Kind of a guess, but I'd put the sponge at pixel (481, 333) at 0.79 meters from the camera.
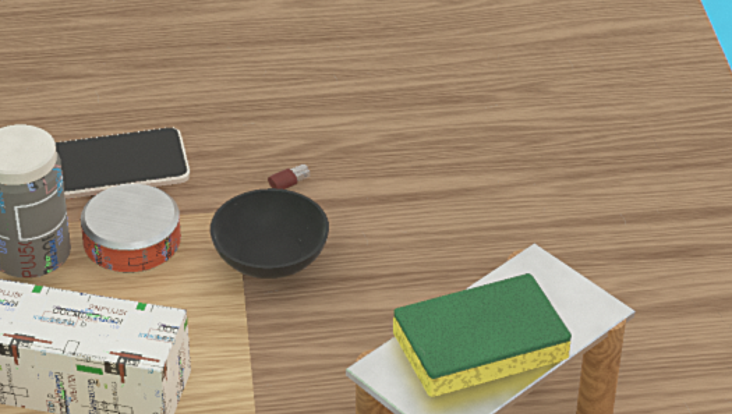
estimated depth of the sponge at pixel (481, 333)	1.38 meters.
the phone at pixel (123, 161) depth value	1.75 meters.
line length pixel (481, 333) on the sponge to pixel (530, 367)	0.04 meters.
